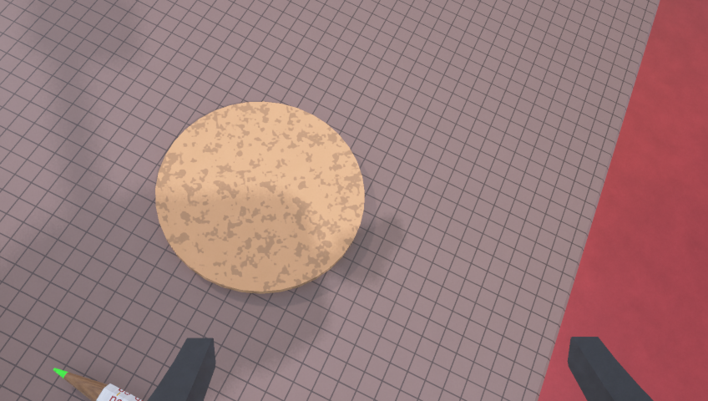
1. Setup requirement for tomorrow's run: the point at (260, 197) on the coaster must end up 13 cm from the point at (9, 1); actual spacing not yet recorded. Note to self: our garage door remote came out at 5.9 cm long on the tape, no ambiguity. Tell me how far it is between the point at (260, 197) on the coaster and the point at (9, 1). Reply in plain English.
Close to 16.7 cm.
